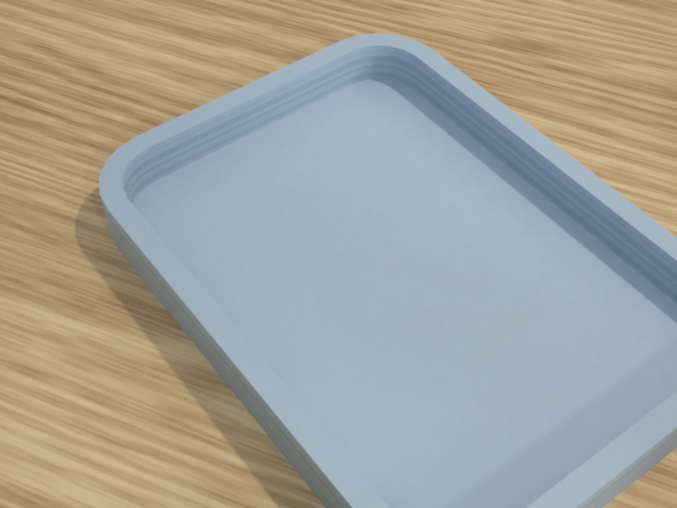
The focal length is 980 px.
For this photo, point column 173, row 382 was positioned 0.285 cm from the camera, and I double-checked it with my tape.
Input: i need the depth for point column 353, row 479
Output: 0.245 metres.
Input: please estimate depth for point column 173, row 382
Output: Roughly 0.285 metres. The 0.285 cm figure must have the wrong number or unit.
